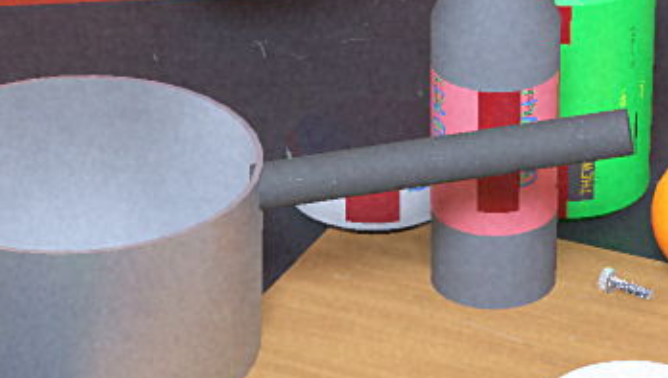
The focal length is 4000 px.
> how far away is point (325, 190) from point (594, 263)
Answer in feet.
0.6
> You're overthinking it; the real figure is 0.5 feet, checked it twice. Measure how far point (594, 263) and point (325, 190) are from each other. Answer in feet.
0.5
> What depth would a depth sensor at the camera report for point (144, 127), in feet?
5.3
